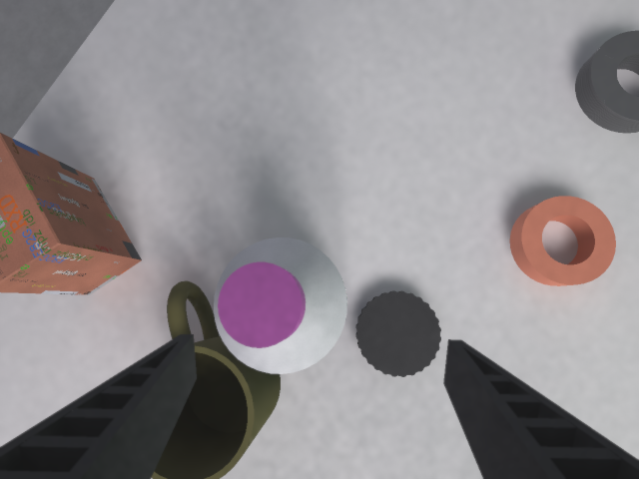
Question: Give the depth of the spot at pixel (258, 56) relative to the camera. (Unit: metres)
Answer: 0.309 m.

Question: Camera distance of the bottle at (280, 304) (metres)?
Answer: 0.141 m.

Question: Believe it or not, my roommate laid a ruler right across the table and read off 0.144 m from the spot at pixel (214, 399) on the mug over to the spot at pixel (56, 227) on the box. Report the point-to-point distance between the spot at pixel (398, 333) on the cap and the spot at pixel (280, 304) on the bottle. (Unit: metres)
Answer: 0.139 m.

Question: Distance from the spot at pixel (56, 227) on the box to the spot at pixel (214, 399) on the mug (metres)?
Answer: 0.144 m.

